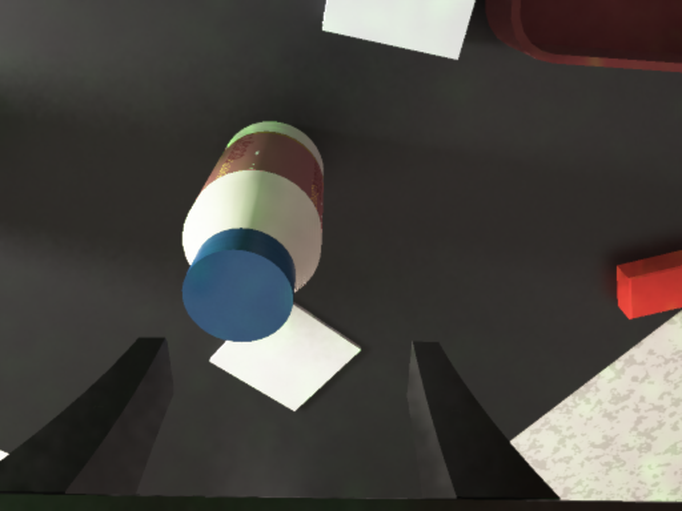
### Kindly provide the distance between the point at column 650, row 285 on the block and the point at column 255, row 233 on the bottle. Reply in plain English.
Looks like 19.7 cm.

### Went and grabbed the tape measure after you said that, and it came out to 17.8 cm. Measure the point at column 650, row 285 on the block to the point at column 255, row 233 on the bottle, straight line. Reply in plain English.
Straight line: 17.8 cm.

